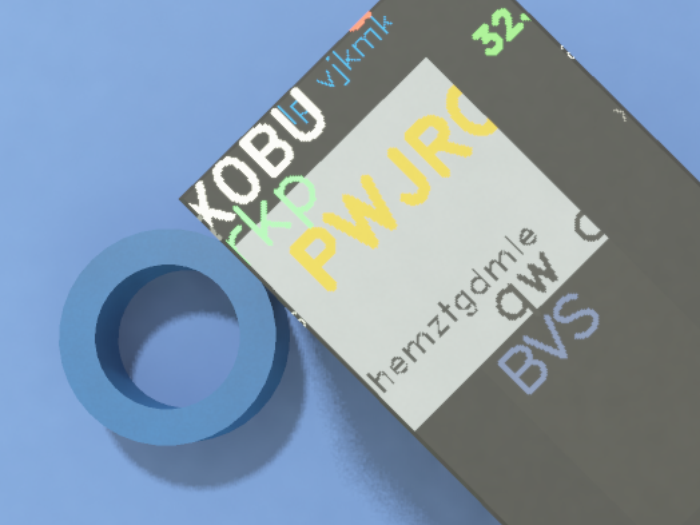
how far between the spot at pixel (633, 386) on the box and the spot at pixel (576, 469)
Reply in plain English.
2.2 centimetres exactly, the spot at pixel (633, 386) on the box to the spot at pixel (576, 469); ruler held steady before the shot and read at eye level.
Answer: The stated value is 2.2 centimetres.
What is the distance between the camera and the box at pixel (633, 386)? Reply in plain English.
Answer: The camera is 33.6 centimetres from the box at pixel (633, 386).
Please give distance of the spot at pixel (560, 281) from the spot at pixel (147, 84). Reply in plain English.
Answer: I get 18.1 centimetres.
